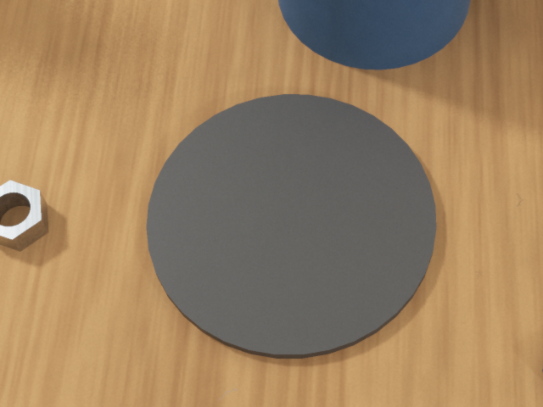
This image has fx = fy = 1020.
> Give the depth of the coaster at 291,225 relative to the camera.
roughly 345 mm
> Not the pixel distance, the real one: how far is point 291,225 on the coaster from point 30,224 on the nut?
roughly 85 mm
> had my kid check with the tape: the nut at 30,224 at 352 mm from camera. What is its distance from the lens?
352 mm
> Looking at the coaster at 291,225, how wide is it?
roughly 102 mm
